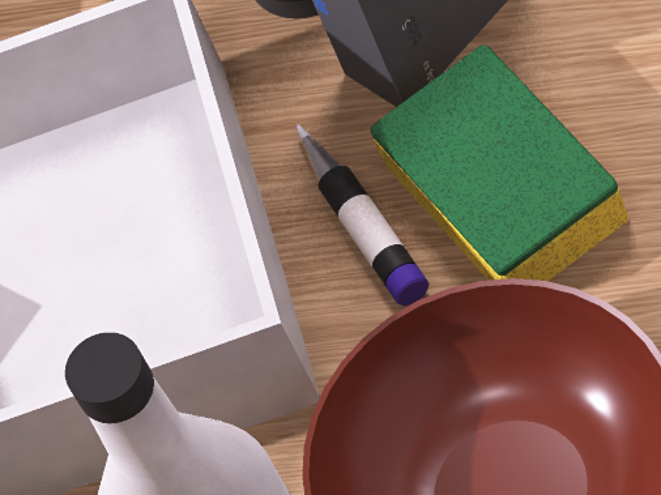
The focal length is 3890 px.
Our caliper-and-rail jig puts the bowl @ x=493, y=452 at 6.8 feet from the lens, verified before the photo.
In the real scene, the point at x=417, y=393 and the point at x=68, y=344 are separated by 0.7 feet, point to point.
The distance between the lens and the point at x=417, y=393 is 6.8 feet.
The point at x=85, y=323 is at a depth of 7.1 feet.
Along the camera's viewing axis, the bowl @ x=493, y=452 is 6.8 feet out.
